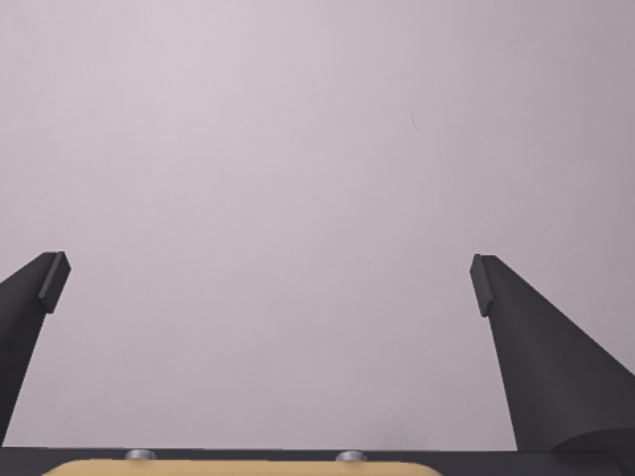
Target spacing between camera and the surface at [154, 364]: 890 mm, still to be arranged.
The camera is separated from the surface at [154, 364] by 416 mm.
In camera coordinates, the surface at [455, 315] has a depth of 405 mm.
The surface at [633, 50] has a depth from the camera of 376 mm.
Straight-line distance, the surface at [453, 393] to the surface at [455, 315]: 58 mm.
